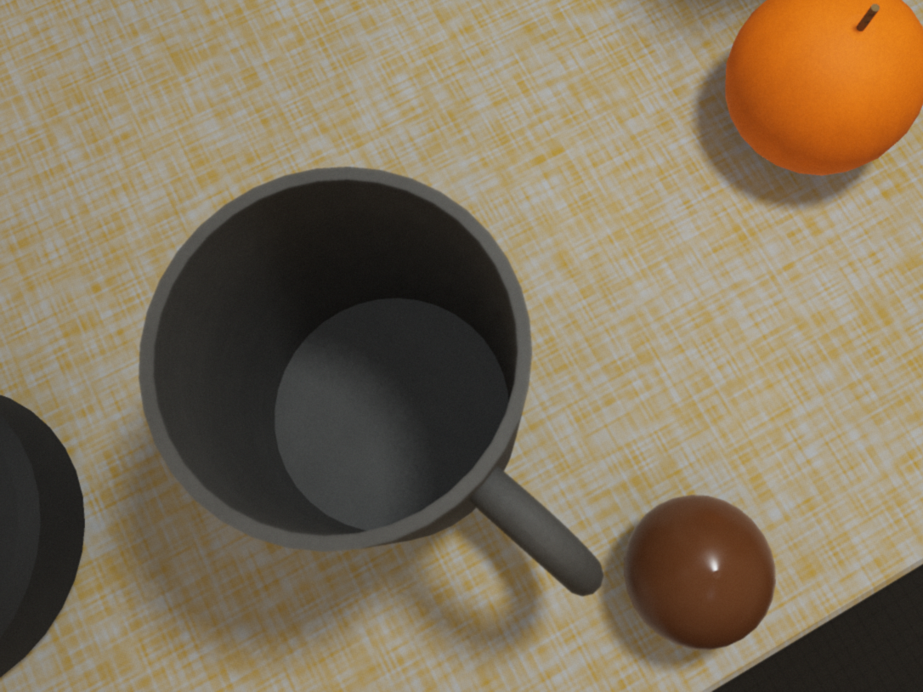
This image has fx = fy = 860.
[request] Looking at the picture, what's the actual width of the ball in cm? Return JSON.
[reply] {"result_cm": 4.1}
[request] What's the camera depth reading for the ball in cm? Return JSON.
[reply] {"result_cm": 22.9}
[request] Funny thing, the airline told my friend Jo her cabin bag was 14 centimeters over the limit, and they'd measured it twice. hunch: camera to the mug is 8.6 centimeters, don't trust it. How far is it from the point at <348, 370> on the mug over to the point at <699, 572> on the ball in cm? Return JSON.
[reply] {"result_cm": 12.5}
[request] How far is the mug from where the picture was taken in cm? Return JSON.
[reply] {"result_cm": 27.9}
